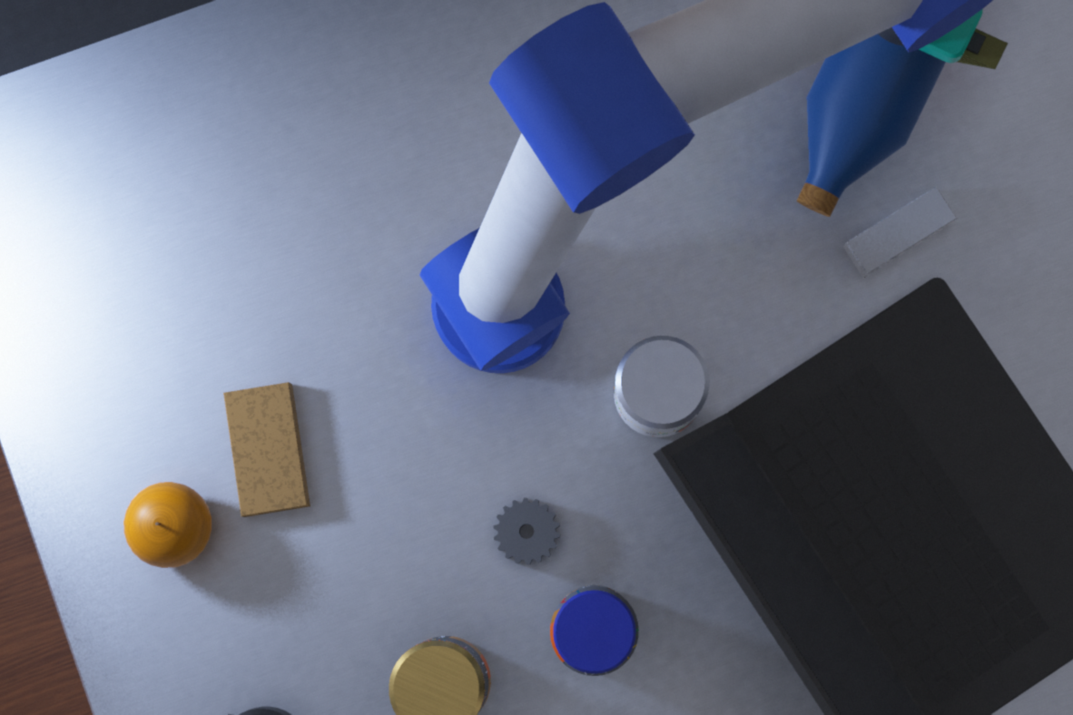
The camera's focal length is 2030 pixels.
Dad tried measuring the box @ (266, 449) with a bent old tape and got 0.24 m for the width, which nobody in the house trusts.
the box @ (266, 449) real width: 0.06 m
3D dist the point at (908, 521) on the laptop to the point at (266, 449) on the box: 0.53 m
